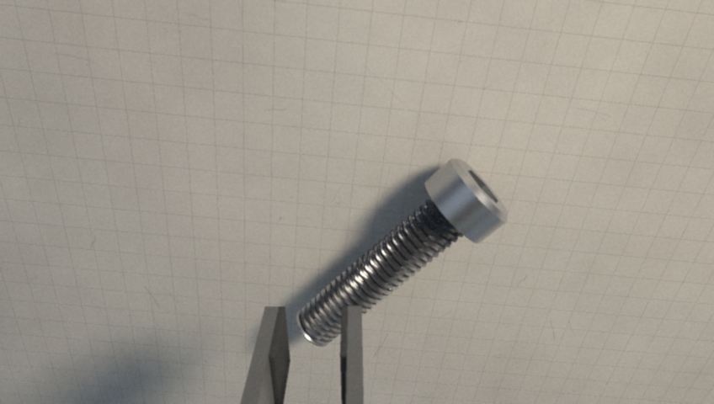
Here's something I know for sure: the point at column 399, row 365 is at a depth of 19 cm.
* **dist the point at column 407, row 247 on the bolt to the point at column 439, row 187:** 2 cm.
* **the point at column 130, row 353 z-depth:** 19 cm.
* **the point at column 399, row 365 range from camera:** 19 cm.
